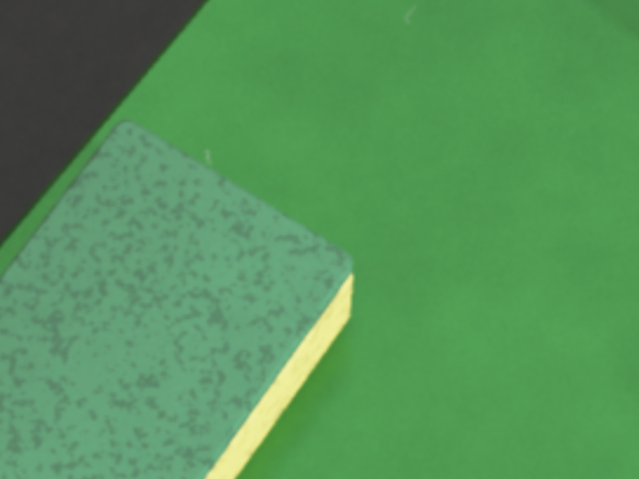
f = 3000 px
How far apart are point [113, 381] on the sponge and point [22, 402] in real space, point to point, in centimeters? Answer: approximately 2.2 cm
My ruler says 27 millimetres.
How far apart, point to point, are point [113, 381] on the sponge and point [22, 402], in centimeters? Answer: 2.7 cm
